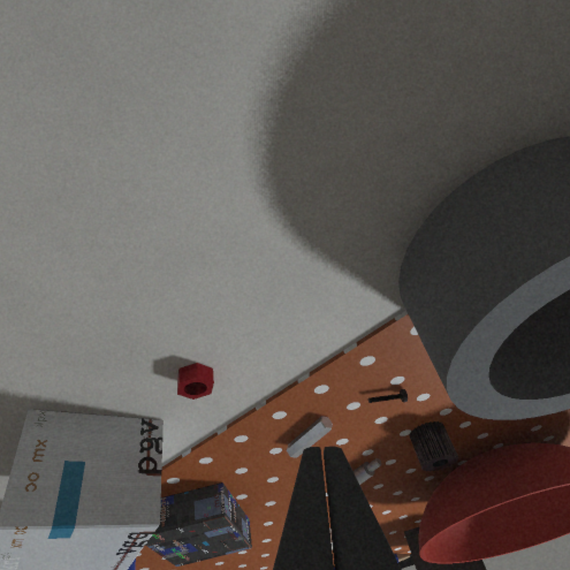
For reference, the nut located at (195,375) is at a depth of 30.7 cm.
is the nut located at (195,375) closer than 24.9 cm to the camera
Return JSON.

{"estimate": false}

